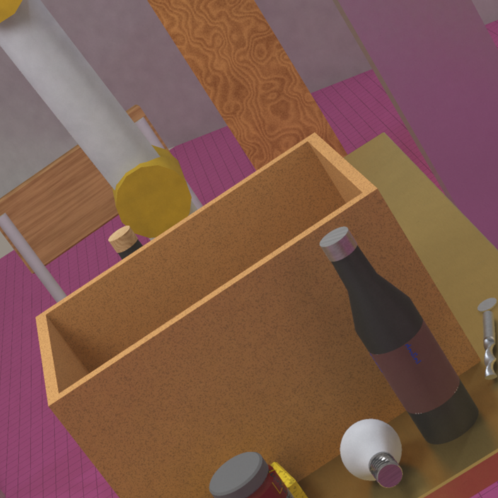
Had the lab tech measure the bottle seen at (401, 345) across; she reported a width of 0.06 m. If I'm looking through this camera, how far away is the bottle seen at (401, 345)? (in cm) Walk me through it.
Real span = 6.0 cm (given)
Edge pixels: (368, 350), (421, 317)
Span in pixels = sqrt((421 - 368)^2 + (350 - 317)^2) = 62 px
Focal length: about 1390 px
Distance = focal length * real span / span in pixels = 1390 * 6.0 / 62 = 134.5 cm
